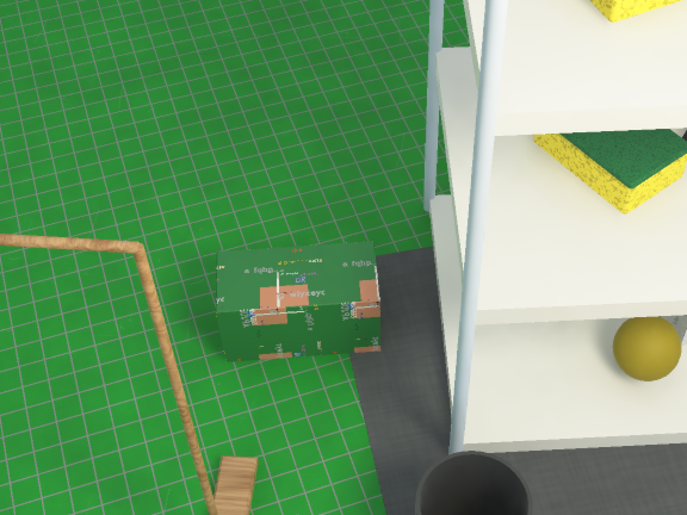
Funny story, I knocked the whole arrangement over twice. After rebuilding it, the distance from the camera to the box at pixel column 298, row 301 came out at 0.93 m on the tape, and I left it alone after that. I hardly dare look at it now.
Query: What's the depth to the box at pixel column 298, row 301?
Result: 0.93 m from the camera.
